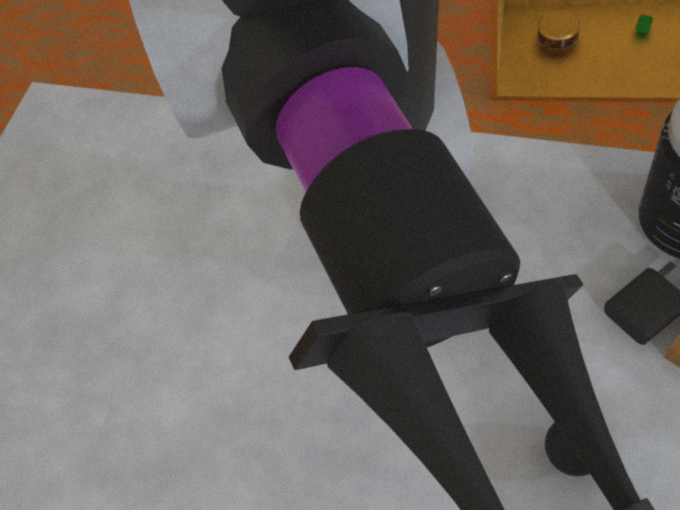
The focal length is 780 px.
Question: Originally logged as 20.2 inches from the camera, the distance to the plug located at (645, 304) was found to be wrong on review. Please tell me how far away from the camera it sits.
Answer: 23.6 inches

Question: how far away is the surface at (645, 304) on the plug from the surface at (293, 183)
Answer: 12.9 inches

